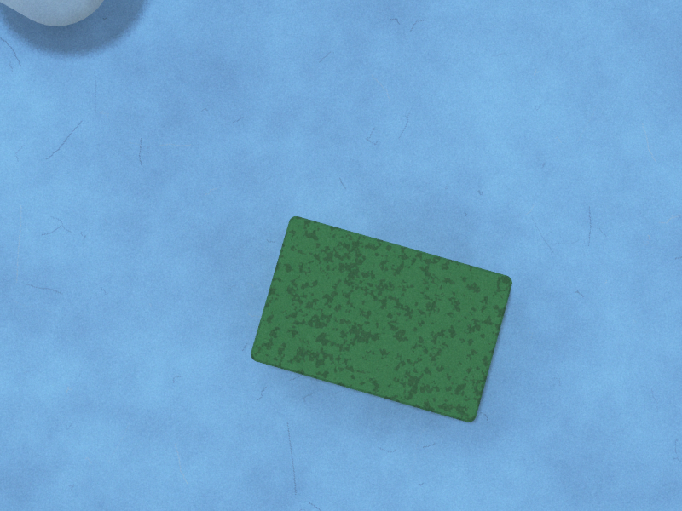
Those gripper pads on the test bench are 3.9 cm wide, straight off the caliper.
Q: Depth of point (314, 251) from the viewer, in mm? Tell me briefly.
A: Seen from the camera, point (314, 251) lies at a depth of 386 mm.
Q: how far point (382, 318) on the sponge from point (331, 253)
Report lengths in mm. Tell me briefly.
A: Measured point to point, point (382, 318) on the sponge and point (331, 253) are 37 mm apart.
